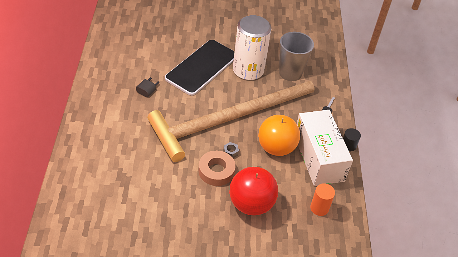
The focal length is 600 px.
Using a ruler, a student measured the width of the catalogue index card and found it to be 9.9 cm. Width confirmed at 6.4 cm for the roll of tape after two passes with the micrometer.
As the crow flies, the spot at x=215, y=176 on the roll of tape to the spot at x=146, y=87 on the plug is 24.6 cm.
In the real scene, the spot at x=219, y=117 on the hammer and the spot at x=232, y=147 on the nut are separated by 6.5 cm, point to point.
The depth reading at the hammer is 112.8 cm.
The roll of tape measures 6.4 cm across.
